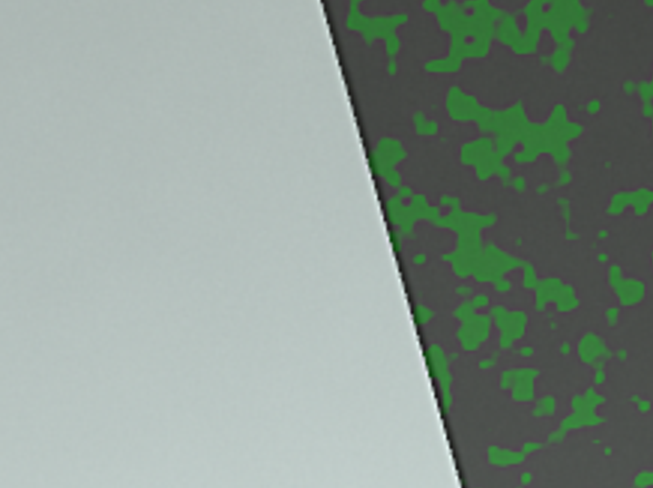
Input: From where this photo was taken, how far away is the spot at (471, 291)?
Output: I'd say 26.5 cm.
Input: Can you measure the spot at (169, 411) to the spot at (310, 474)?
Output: ~3.5 cm
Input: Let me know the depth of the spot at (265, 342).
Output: Roughly 25.8 cm from the viewpoint.
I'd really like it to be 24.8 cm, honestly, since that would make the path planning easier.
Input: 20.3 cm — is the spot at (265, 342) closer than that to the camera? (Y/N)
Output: N
